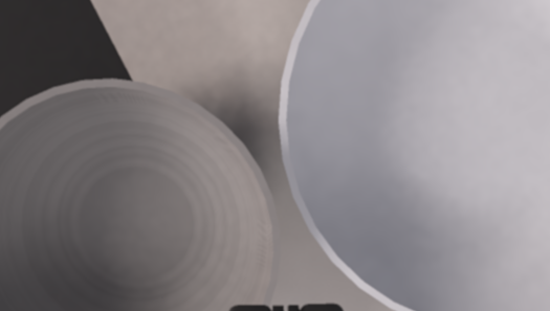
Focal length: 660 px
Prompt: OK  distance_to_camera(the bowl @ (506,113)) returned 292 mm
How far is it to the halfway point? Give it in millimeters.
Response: 146

